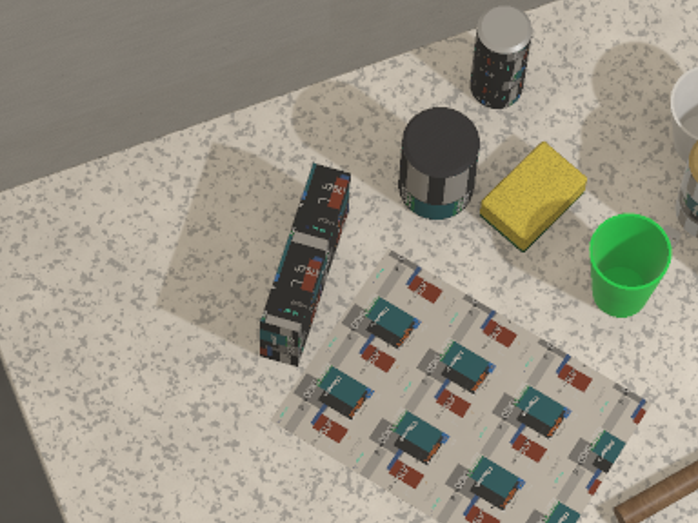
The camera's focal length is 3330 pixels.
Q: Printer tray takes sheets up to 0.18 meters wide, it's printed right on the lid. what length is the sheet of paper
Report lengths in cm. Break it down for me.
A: Distance from the camera ≈ 317.1 cm
Endpoints: (331, 334), (594, 492)
Size in pixels = √((594 − 331)² + (492 − 334)²) = 307 px
Actual size = distance from the camera × size in pixels ÷ focal length = 317.1 × 307 ÷ 3330 = 29.2 cm
